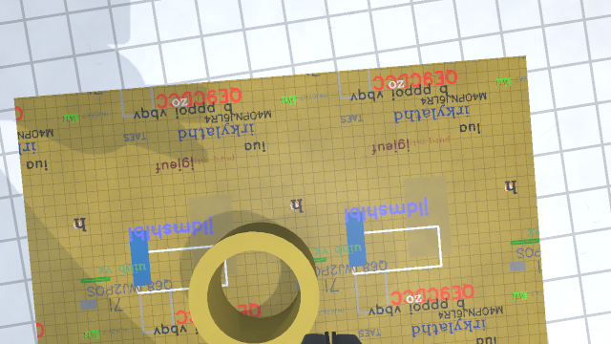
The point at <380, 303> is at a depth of 33 cm.
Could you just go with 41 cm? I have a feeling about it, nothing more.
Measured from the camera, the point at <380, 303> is 33 cm away.
